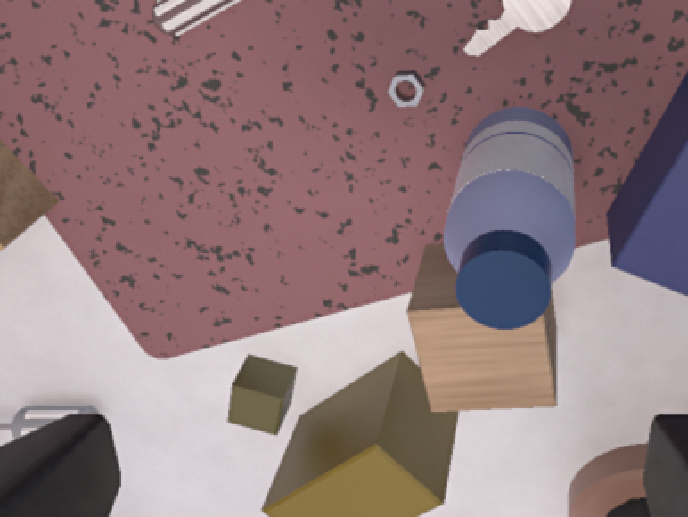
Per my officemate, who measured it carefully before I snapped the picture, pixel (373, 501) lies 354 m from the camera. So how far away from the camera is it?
354 m can't be right. It looks like about 354 mm.

